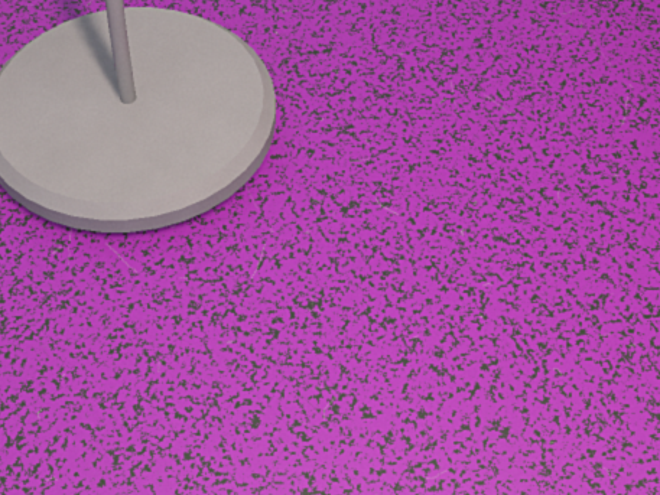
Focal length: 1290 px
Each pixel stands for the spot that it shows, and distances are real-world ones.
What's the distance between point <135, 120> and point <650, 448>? About 9.8 inches.
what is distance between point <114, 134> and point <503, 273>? About 6.8 inches.
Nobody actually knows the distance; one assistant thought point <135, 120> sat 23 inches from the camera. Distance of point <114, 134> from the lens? About 21.4 inches.
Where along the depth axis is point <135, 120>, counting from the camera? About 21.6 inches.
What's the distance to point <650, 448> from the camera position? About 18.6 inches.
